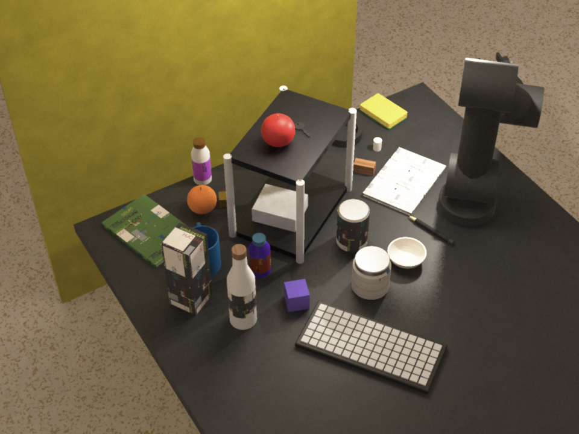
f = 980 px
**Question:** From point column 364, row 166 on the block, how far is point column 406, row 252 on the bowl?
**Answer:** 28 cm.

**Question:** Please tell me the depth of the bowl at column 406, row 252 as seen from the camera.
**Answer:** 231 cm.

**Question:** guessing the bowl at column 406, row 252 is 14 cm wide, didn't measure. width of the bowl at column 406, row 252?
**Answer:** 9 cm.

